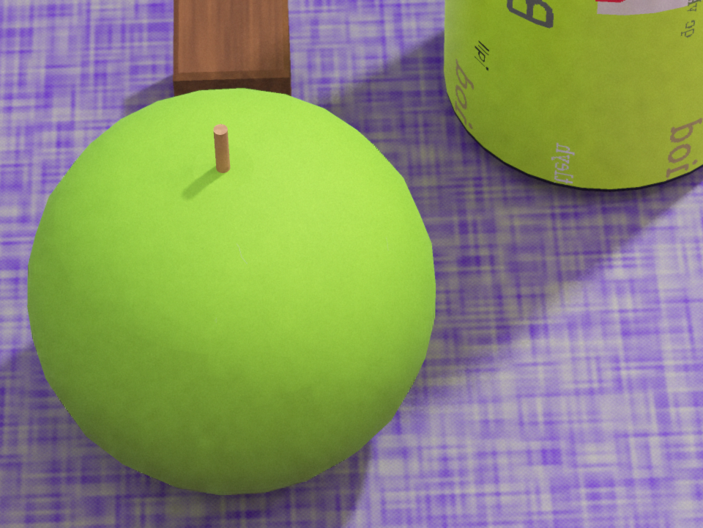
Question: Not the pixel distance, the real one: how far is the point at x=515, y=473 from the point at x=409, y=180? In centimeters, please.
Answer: 7.6 cm

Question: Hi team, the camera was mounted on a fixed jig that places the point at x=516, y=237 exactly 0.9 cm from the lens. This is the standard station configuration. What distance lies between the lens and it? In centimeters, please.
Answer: Roughly 60.8 cm. The 0.9 cm figure must have the wrong number or unit.

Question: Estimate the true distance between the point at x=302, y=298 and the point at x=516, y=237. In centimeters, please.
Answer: 9.7 cm

